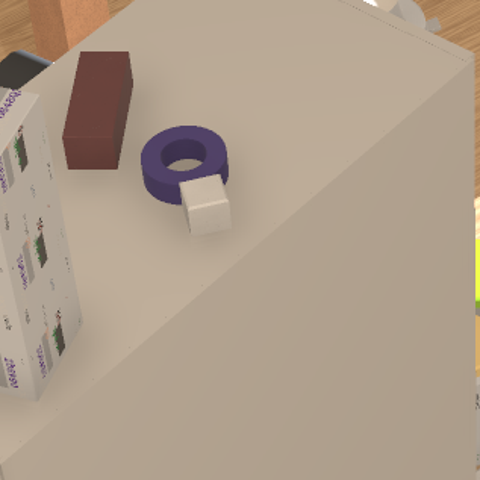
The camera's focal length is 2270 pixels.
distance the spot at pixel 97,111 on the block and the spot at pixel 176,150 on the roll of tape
0.06 m
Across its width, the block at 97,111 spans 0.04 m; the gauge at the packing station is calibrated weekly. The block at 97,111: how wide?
0.04 m
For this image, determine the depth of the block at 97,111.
1.56 m
